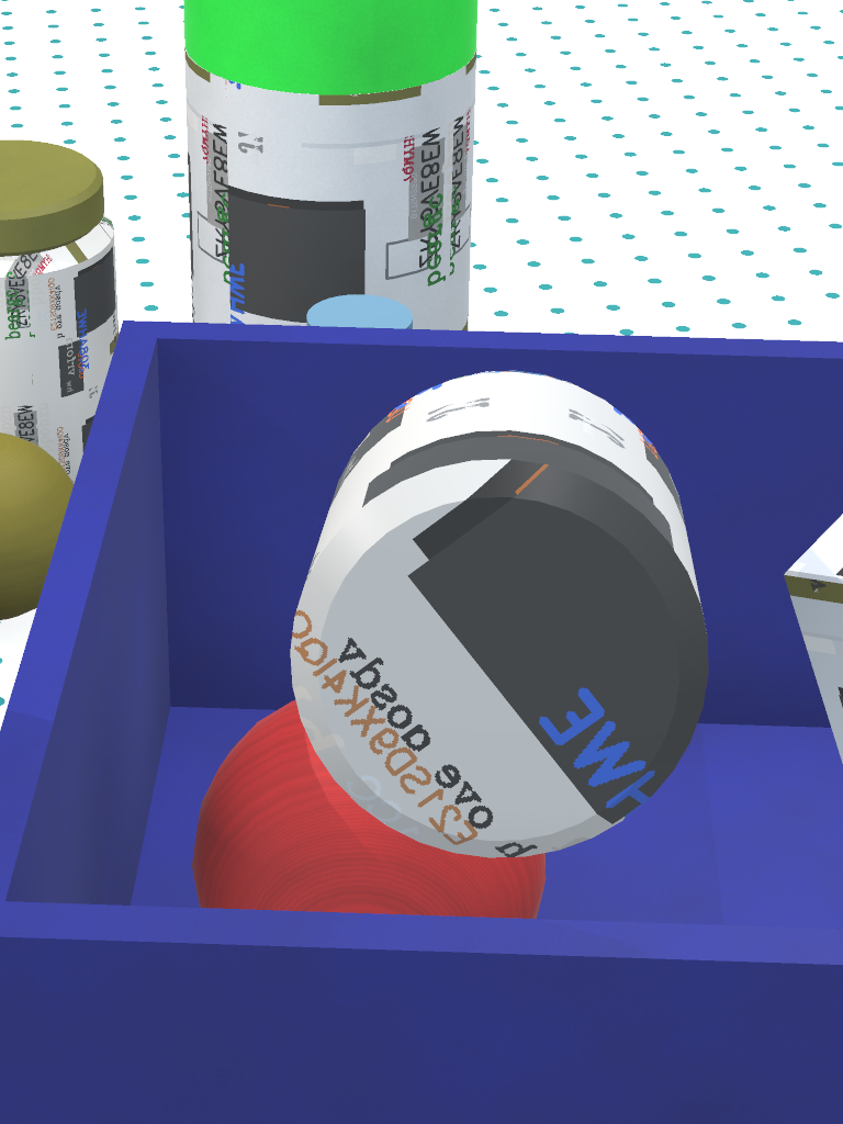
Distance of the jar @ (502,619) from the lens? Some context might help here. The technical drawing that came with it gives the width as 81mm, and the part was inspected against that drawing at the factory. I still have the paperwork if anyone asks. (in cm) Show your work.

True size = 8.1 cm (given)
Endpoints: (291, 657), (695, 576)
Size in the image = sqrt((695 - 291)**2 + (657 - 576)**2) = 412 px
Focal length ~ 2580 px
Depth = focal length * true size / size in the image = 2580 * 8.1 / 412 = 50.7 cm
